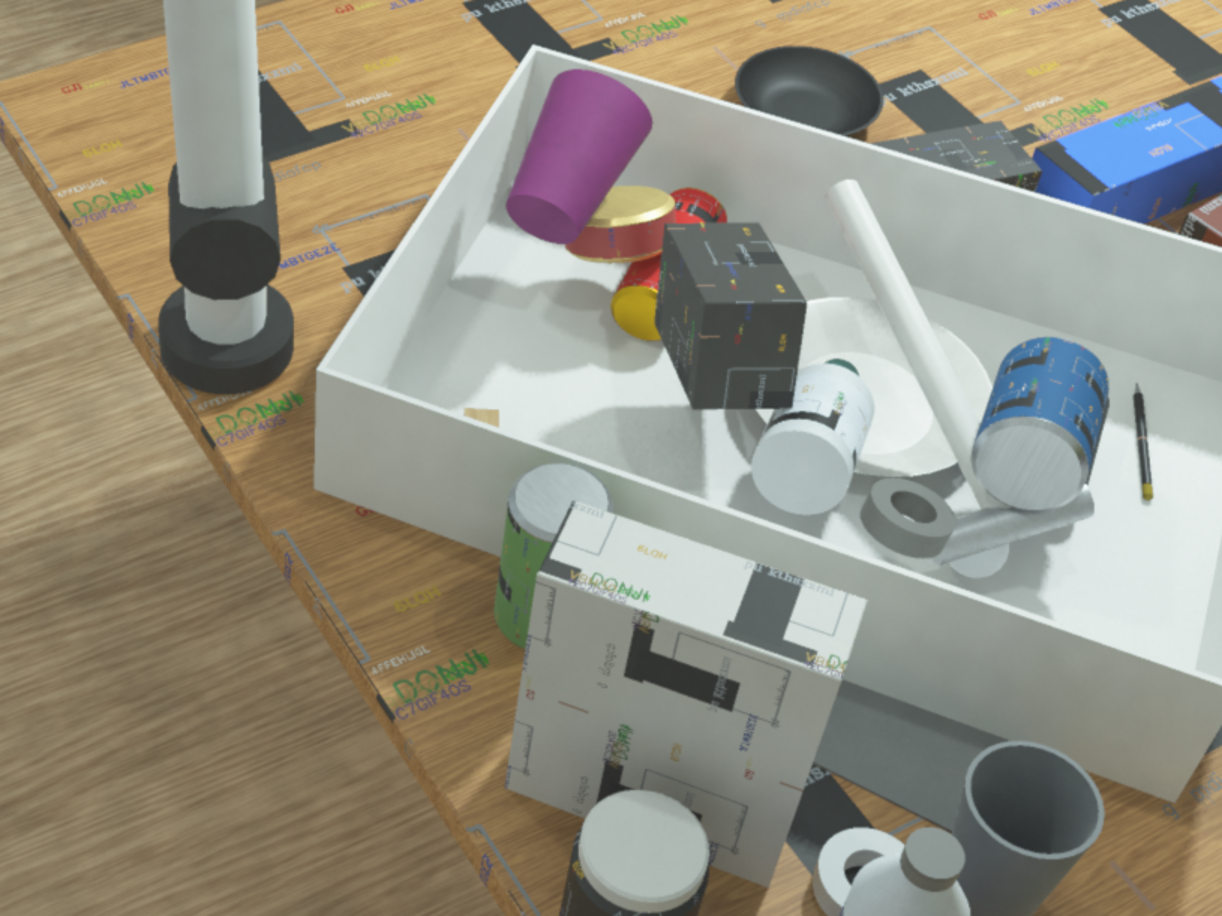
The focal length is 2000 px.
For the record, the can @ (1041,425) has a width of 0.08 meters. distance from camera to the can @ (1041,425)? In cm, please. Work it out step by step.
True size = 8.0 cm, as given
Opposite edges: (986, 405), (1095, 441)
Size in pixels = sqrt((1095 - 986)^2 + (441 - 405)^2) = 115 px
Depth = focal length * true size / size in pixels = 2000 * 8.0 / 115 = 139.1 cm
